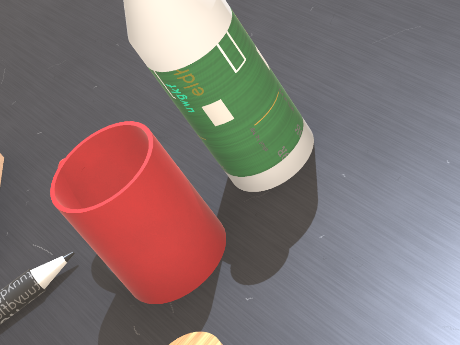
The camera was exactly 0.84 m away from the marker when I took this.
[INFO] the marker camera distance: 0.84 m.
